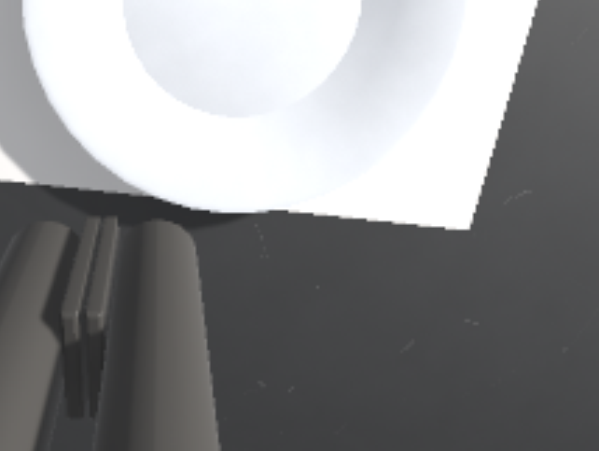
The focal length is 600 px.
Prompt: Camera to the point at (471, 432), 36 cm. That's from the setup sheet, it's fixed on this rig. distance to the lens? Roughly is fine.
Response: 36 cm

